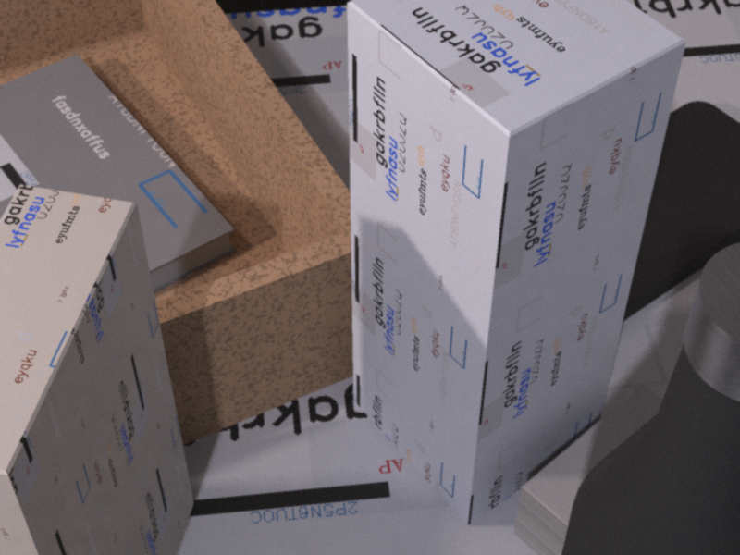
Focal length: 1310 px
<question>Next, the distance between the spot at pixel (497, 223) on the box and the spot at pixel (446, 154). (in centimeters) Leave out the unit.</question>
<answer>2.5</answer>
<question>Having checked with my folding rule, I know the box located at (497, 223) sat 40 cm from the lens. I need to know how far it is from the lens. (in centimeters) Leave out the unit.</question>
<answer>40</answer>
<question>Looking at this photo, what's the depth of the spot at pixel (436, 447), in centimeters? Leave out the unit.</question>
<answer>52.1</answer>
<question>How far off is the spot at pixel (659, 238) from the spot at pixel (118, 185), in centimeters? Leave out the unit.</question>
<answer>26.2</answer>
